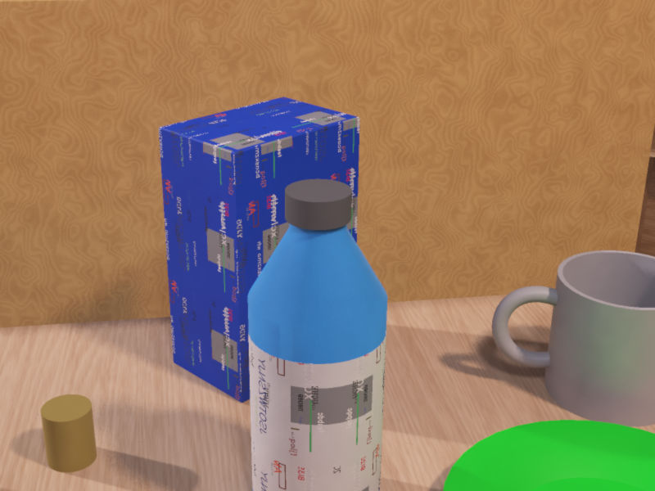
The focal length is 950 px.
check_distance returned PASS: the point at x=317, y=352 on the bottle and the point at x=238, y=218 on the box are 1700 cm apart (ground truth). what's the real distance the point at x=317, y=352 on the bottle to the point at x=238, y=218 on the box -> Roughly 13.6 cm. The 1700 cm figure must have the wrong number or unit.
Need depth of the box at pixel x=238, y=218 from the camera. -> around 52.9 cm
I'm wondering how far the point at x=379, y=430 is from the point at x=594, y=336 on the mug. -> around 15.9 cm
